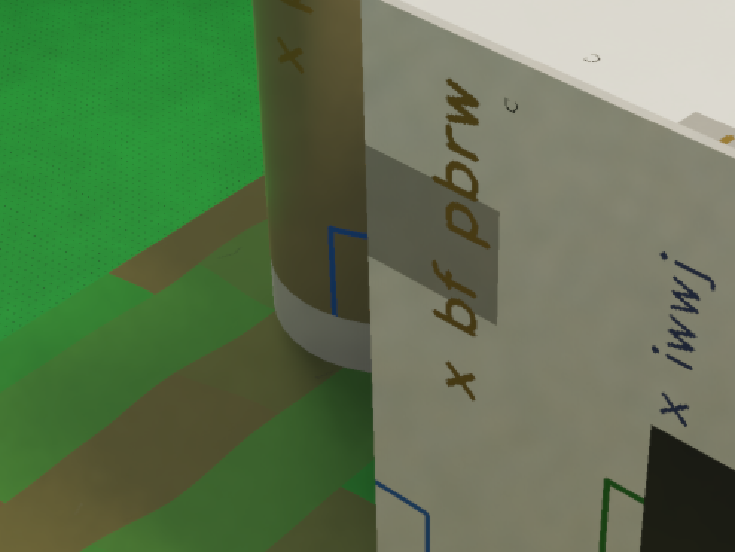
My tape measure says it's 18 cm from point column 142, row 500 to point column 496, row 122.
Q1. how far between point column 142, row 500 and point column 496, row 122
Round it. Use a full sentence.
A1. From point column 142, row 500 to point column 496, row 122 it is 18 cm.

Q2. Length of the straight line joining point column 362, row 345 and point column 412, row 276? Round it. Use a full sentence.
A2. Measured point to point, point column 362, row 345 and point column 412, row 276 are 15 cm apart.

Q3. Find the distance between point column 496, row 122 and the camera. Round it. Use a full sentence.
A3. The z-distance from the camera to point column 496, row 122 is 26 cm.

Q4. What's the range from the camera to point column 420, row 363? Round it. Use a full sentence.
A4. The camera is separated from point column 420, row 363 by 30 cm.

